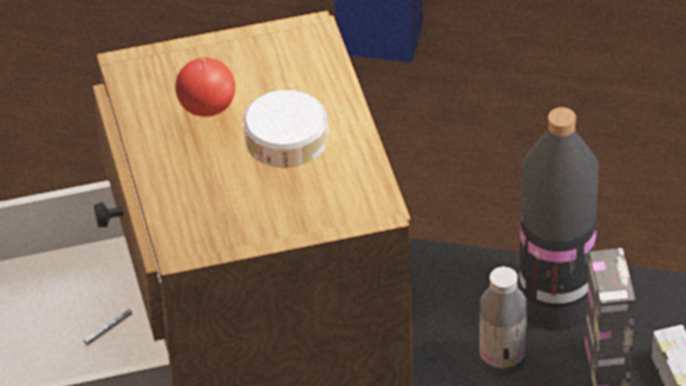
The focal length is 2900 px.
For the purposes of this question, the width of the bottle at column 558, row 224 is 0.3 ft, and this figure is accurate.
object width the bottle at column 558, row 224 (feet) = 0.3
